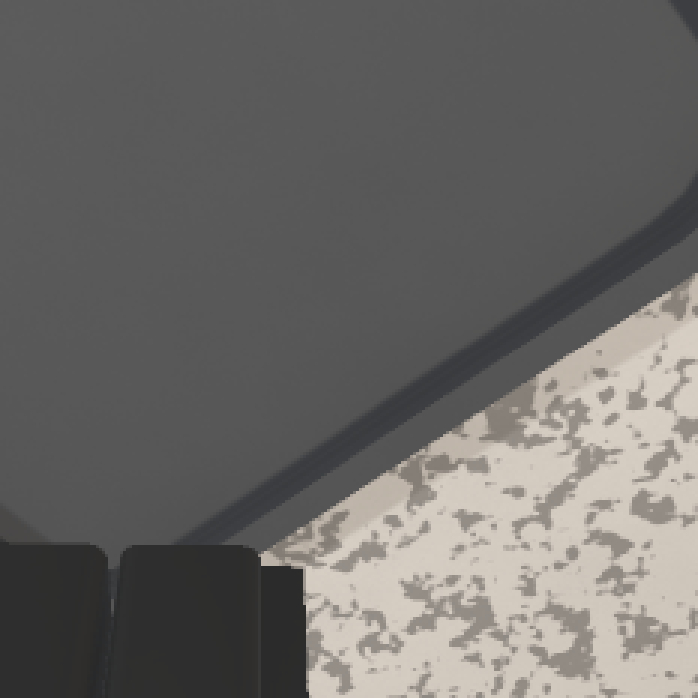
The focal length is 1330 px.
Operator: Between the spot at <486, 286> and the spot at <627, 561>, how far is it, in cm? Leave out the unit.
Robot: 6.6
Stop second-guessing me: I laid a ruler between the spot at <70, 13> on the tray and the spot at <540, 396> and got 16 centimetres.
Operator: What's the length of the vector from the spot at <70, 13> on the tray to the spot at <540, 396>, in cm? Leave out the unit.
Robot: 16
